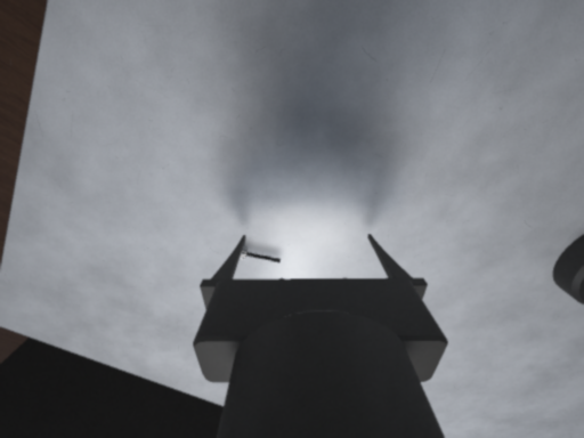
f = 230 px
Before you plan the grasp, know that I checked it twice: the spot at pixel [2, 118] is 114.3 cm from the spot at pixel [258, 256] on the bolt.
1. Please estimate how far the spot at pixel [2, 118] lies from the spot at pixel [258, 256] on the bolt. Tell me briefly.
I get 114.3 cm.
